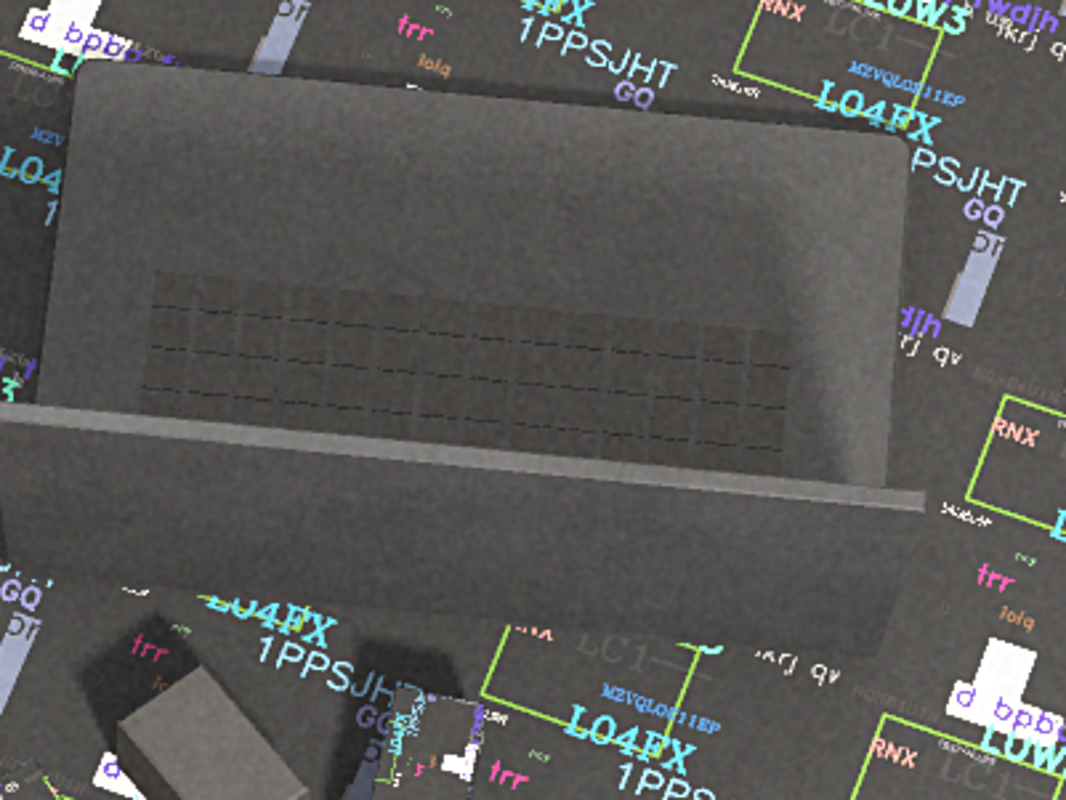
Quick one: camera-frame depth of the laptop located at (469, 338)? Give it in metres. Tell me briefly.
Close to 2.96 m.
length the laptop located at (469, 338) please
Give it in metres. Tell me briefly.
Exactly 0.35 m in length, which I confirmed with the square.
0.35 m.
